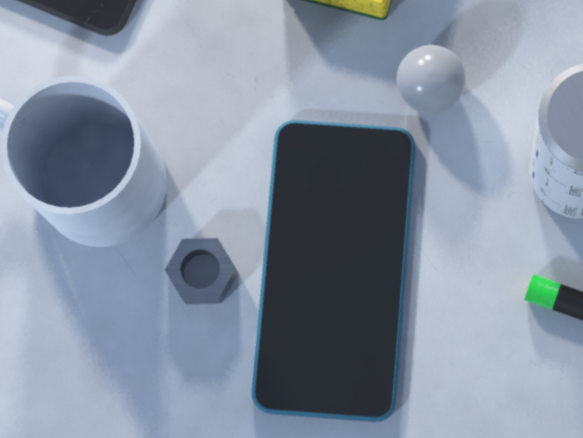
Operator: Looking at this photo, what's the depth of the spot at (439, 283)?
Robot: 46.5 inches.
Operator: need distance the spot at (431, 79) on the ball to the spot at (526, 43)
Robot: 2.7 inches.
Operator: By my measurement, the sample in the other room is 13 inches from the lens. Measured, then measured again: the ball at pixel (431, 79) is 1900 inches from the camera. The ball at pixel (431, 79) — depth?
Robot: 1900 inches can't be right. It looks like about 45.8 inches.
